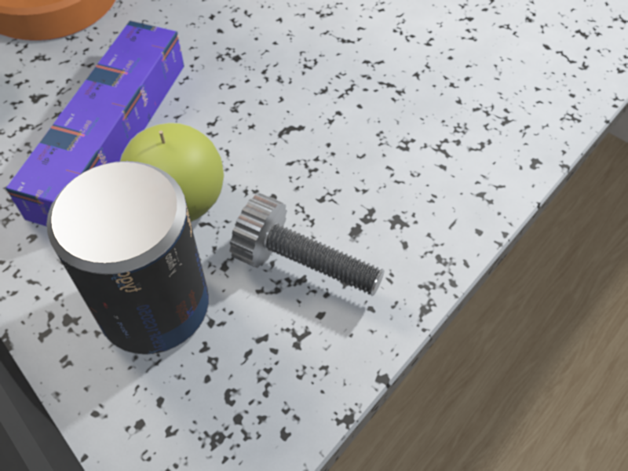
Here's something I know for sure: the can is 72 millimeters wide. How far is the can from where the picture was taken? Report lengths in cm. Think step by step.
Physical size ~ 7.2 cm (given)
Edges: (77, 290), (191, 224)
Size in the image = sqrt((191 - 77)**2 + (290 - 224)**2) = 132 px
Focal length ~ 670 px
Distance from the camera = focal length * physical size / size in the image = 670 * 7.2 / 132 = 36.5 cm
